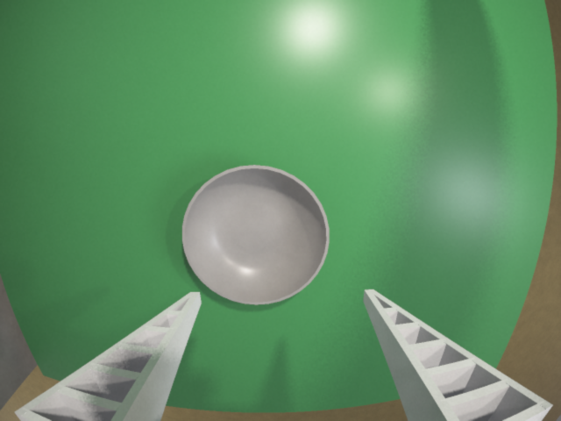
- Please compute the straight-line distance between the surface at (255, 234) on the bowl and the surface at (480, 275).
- 335 millimeters
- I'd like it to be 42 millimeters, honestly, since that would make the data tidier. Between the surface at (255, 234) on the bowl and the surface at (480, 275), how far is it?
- 335 millimeters
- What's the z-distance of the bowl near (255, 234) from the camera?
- 319 millimeters
